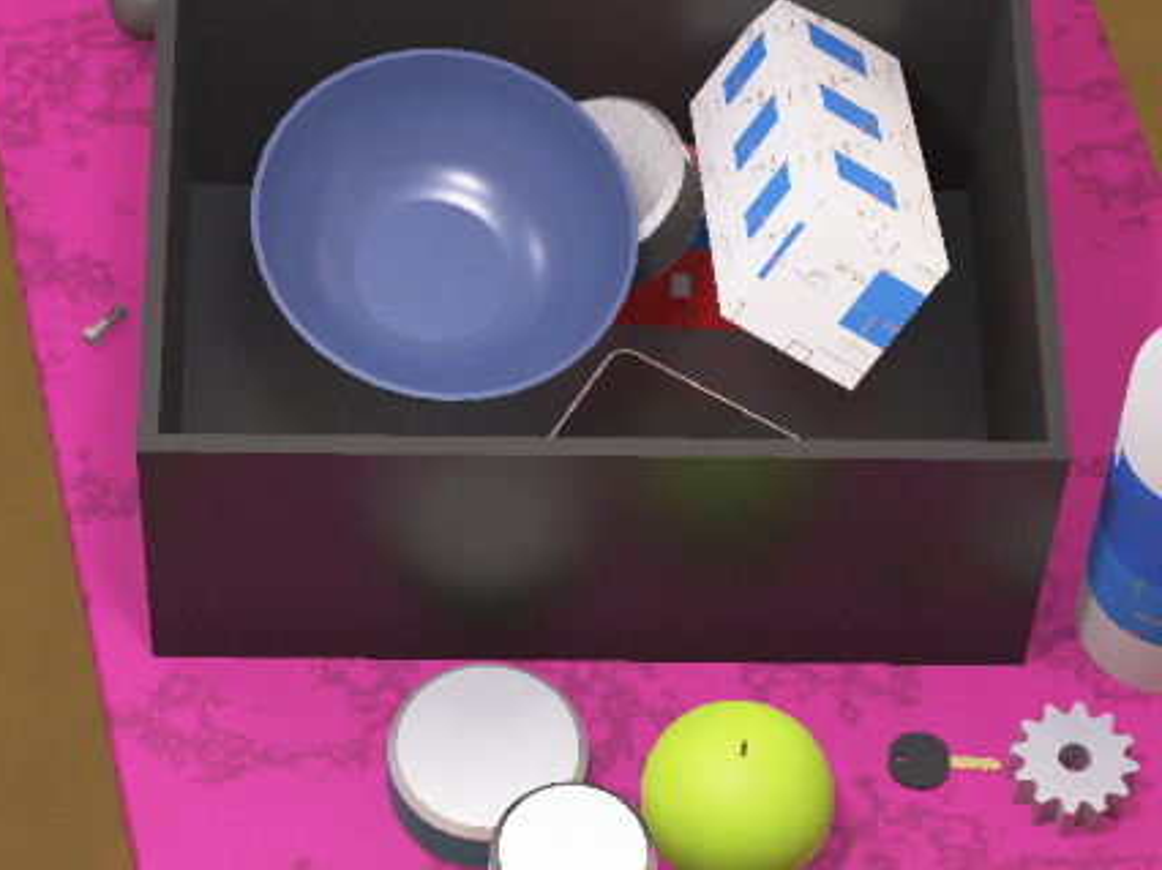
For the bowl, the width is 0.16 m.
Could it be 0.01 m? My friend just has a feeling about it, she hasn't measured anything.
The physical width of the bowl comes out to 0.16 m.
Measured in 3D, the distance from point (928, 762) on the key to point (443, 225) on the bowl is 0.31 m.
